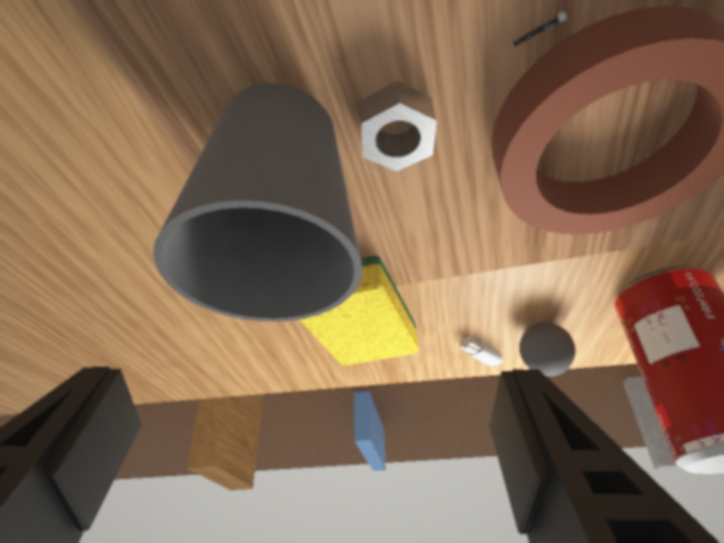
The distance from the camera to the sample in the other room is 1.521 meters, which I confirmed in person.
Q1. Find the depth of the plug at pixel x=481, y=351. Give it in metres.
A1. 0.398 meters

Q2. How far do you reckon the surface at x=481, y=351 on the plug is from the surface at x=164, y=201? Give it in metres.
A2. 0.274 meters

